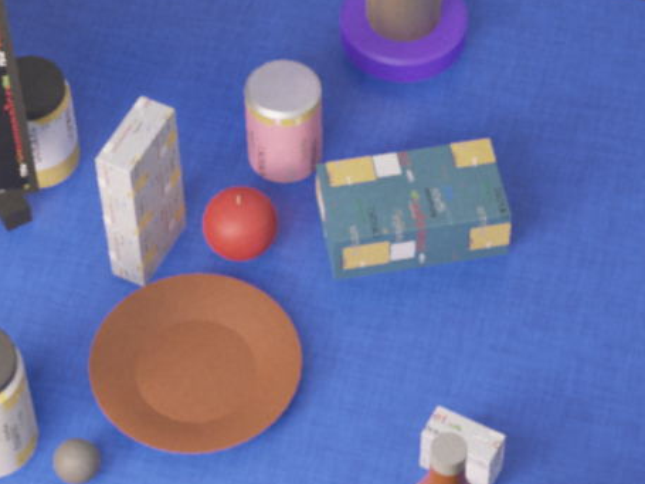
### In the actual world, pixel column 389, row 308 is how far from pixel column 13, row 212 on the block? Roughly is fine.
Approx. 0.4 metres.

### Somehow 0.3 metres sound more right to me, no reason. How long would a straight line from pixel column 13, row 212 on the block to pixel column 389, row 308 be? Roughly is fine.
Approx. 0.4 metres.

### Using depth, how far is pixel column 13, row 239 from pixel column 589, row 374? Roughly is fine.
Approx. 0.6 metres.

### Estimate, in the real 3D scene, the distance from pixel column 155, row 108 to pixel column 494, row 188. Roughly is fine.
Approx. 0.3 metres.

